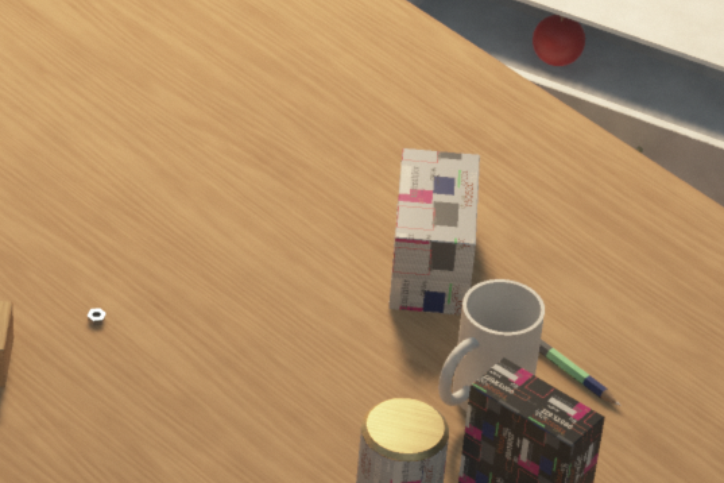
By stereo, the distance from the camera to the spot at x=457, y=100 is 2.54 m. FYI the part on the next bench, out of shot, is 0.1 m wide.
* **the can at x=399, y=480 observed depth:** 2.03 m
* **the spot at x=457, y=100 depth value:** 2.54 m
